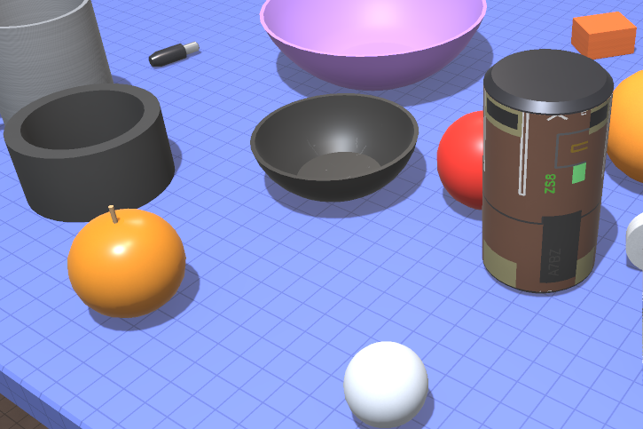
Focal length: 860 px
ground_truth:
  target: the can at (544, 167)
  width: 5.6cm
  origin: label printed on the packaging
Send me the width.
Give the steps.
Physical size = 5.6 cm (your figure)
So the width is 5.6 cm.
